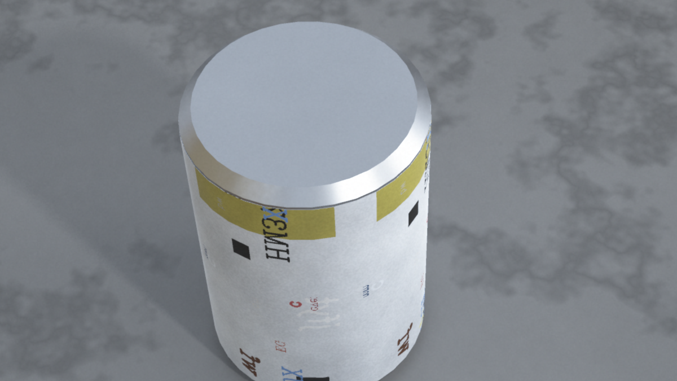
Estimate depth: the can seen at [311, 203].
Around 36 cm
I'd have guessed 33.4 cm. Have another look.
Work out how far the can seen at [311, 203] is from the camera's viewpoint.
Around 36 cm
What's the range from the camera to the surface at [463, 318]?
Around 46.2 cm
